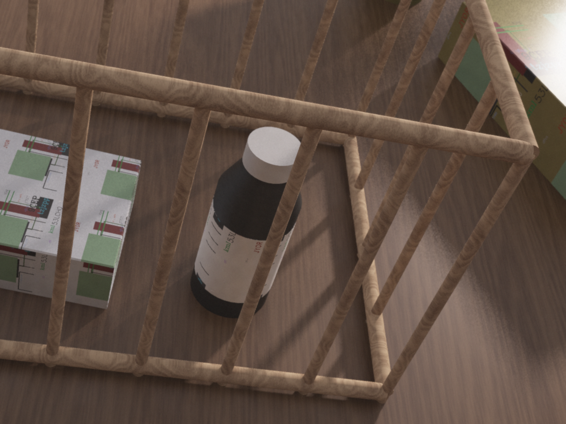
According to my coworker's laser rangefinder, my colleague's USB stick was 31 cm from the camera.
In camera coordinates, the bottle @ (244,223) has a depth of 47.5 cm.
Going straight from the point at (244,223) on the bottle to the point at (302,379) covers 9.6 cm.
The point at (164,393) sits 48.4 cm from the camera.
